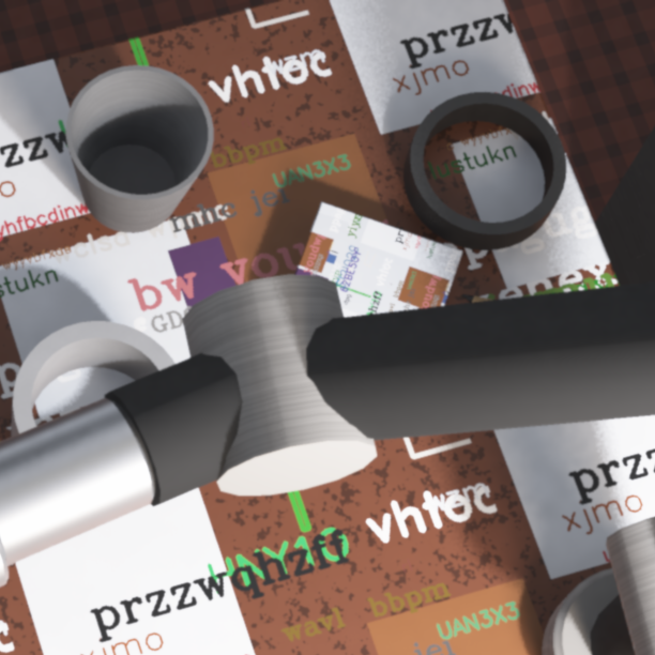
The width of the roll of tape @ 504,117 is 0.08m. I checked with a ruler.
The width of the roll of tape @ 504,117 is 0.08m.
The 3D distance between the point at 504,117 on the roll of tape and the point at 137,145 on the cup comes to 0.19m.
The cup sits 1.29m from the camera.
